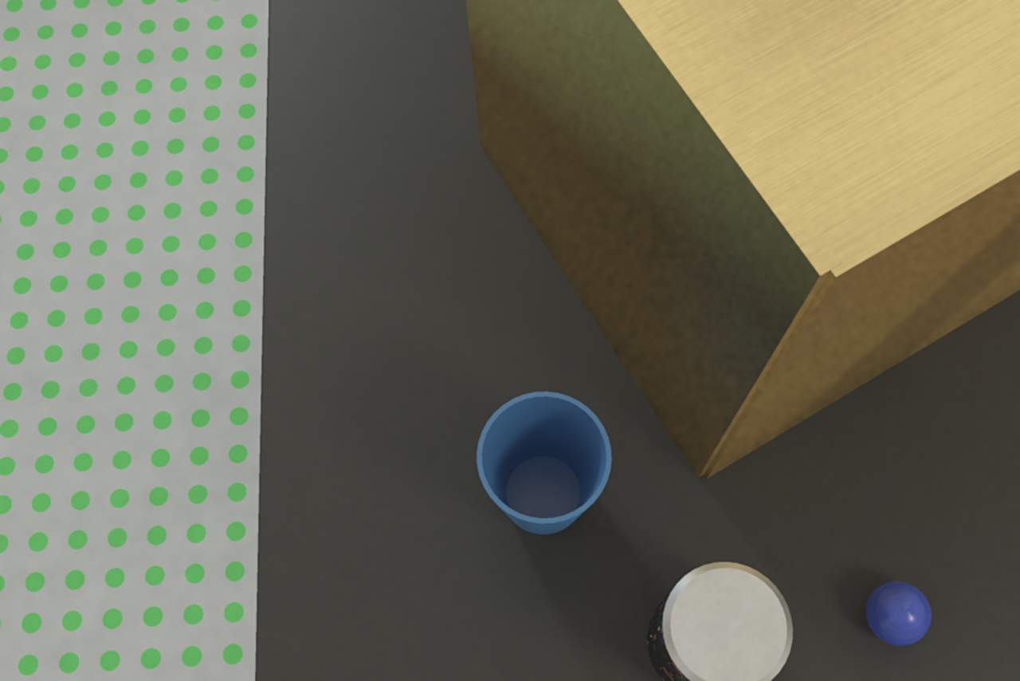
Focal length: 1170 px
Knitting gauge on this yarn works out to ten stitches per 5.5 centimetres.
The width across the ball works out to 4 centimetres.
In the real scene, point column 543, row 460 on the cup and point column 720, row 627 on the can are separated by 19 centimetres, point to point.
